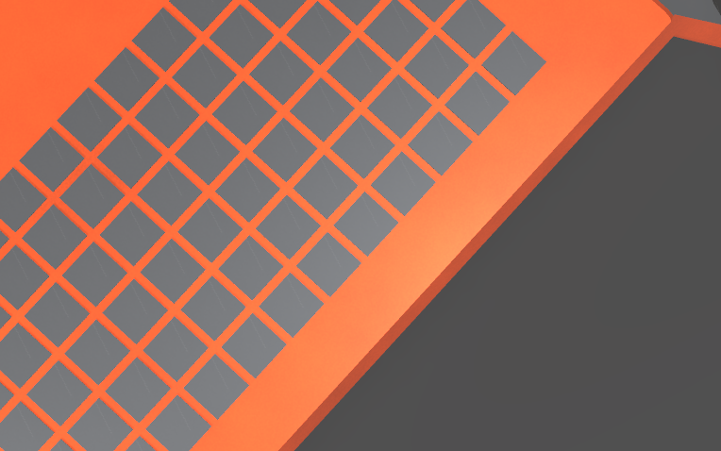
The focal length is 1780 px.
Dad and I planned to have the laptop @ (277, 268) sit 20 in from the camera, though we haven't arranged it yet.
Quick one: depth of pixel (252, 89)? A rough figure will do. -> 24 in.
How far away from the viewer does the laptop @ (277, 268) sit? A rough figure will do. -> 24 in.
